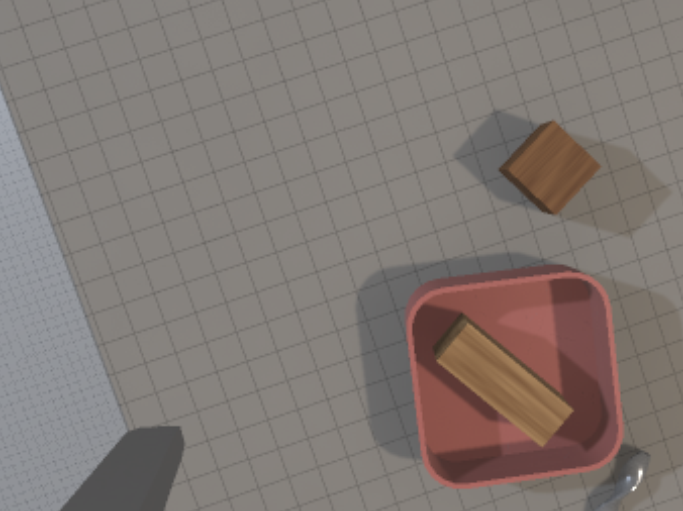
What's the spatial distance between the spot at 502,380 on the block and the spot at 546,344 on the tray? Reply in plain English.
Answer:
The spot at 502,380 on the block and the spot at 546,344 on the tray are 0.039 metres apart.
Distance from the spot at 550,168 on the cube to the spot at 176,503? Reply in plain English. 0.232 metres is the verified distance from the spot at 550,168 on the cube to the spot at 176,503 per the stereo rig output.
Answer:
From the spot at 550,168 on the cube to the spot at 176,503 it is 0.232 metres.
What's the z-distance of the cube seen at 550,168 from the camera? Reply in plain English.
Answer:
The z-distance from the camera to the cube seen at 550,168 is 0.325 metres.
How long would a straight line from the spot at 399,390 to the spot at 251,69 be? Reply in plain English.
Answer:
From the spot at 399,390 to the spot at 251,69 it is 0.164 metres.
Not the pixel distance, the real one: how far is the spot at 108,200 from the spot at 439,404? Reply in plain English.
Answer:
The vector from the spot at 108,200 to the spot at 439,404 has a length of 0.179 metres.
